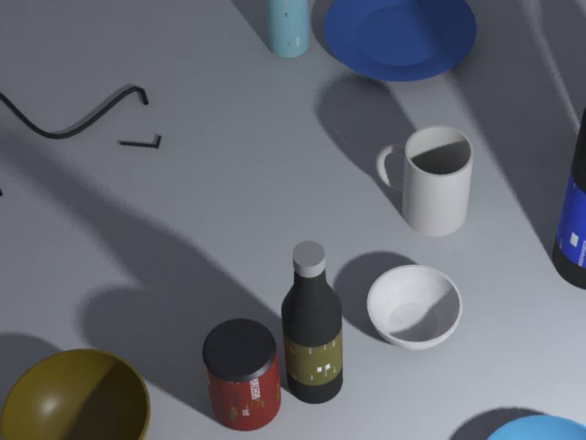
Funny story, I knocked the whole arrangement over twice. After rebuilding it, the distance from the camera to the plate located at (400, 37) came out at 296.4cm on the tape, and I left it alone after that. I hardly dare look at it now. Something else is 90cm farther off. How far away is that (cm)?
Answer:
386.4
